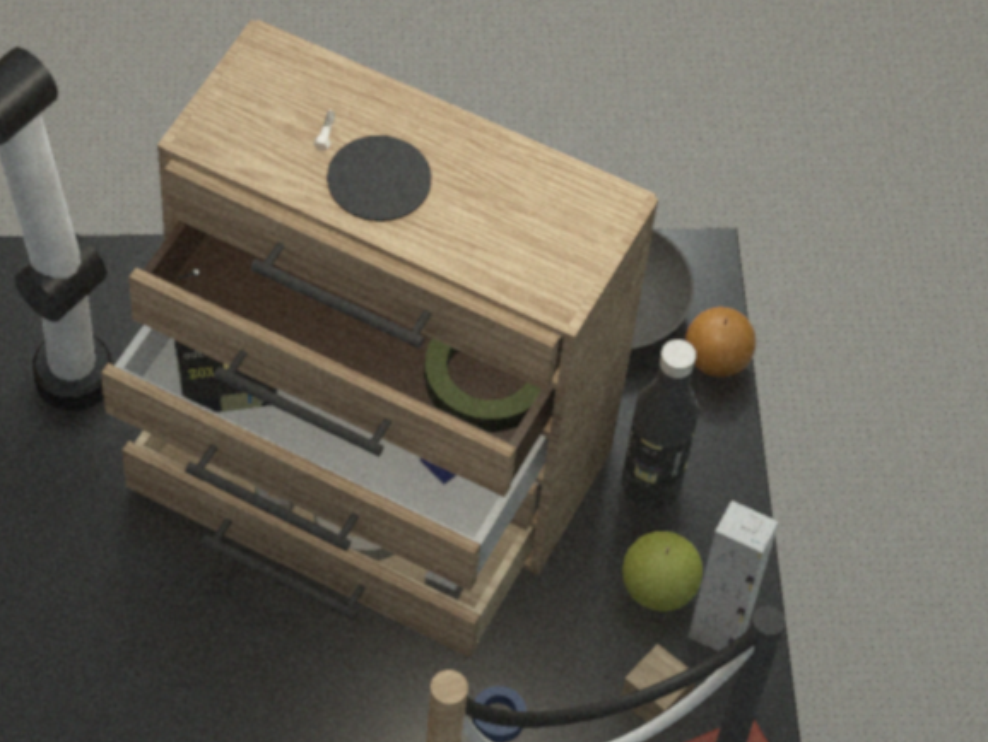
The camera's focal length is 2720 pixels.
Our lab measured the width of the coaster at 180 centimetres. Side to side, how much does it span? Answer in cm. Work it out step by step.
180 centimetres can't be right, so I'll go by the picture.
Depth ~ 236.1 cm
Endpoints: (327, 178), (431, 178)
Size in pixels = 431 - 327 = 104 px
Real size = depth * size in pixels / focal length = 236.1 * 104 / 2720 = 9.0 cm
